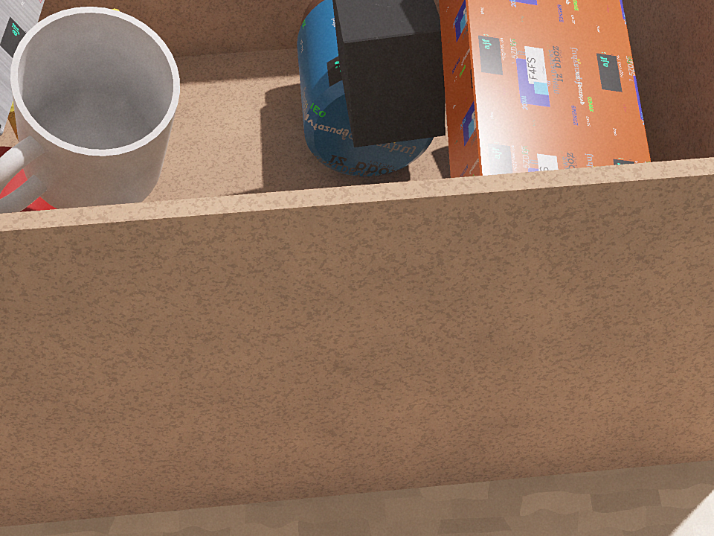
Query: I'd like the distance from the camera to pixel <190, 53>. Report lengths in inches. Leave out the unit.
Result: 29.1
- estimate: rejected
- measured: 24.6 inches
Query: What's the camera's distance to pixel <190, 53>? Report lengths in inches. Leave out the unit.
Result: 24.6
